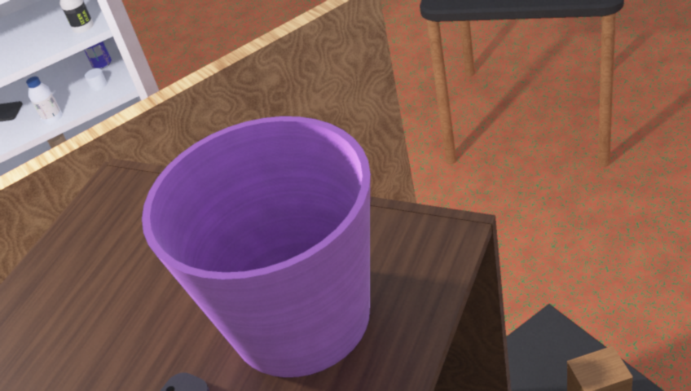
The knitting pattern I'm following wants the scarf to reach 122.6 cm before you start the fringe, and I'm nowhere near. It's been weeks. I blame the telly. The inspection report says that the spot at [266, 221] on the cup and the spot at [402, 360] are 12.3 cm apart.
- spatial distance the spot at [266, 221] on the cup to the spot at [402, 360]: 12.3 cm
